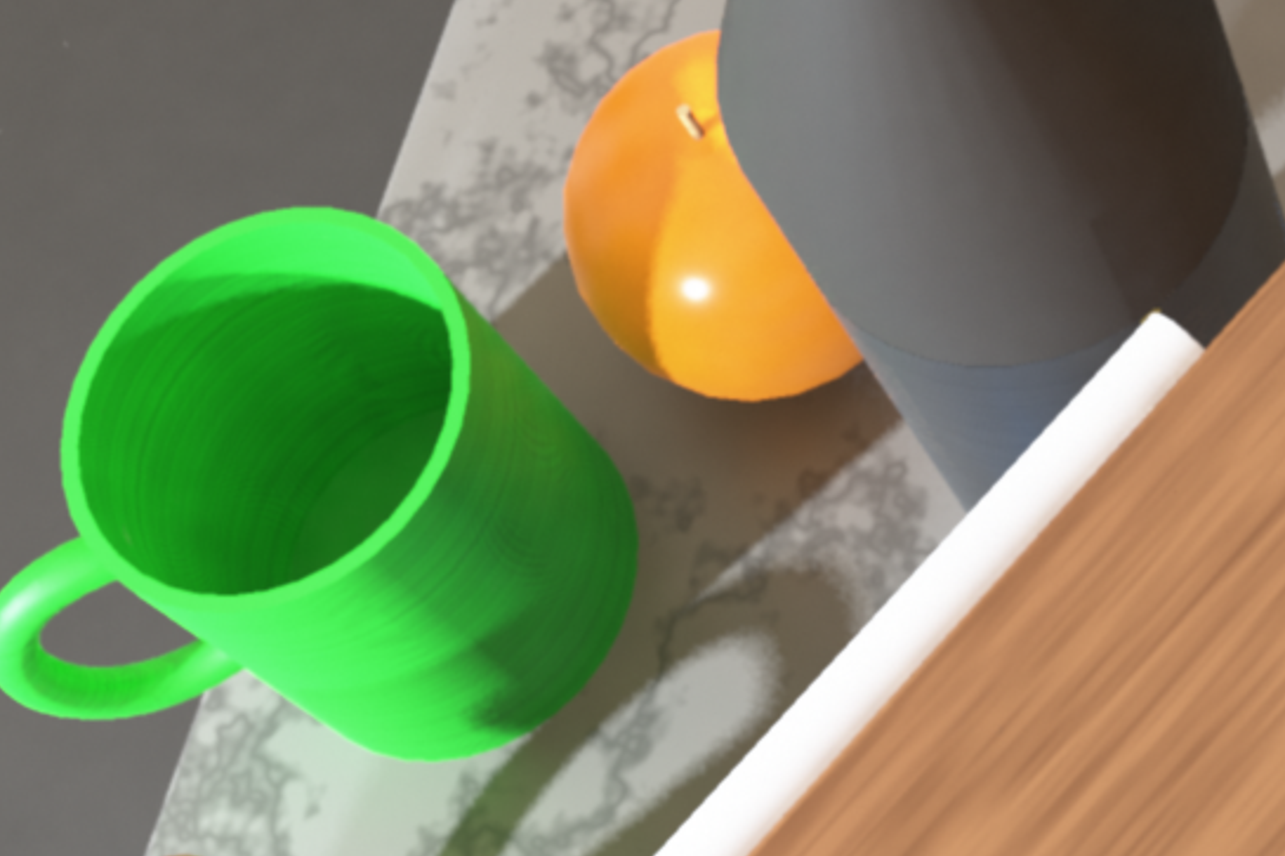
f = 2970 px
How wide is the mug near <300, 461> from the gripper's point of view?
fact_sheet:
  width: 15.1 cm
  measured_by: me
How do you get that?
Physical size ≈ 15.1 cm (your figure)
So the width is 15.1 cm.
